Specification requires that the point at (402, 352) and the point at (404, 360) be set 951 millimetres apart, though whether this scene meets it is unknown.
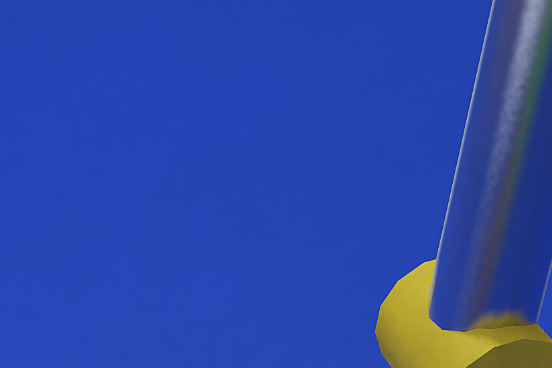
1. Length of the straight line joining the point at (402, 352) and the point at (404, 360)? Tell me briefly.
~3 millimetres
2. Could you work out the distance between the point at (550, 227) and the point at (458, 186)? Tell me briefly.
Looks like 38 millimetres.
